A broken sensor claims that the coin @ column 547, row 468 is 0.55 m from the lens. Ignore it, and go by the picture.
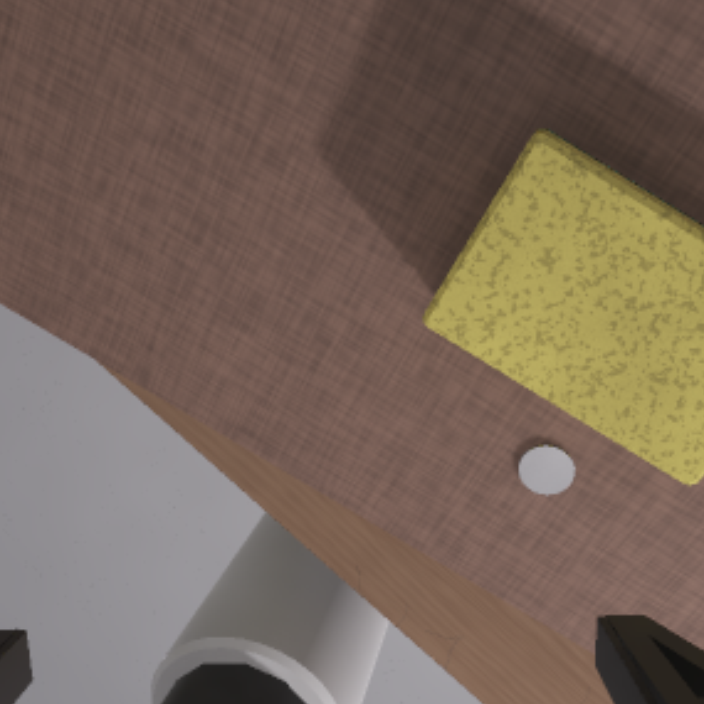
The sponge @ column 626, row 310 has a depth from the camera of 0.218 m.
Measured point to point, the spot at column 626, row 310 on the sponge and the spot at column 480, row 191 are 0.061 m apart.
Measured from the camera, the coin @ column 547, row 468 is 0.27 m away.
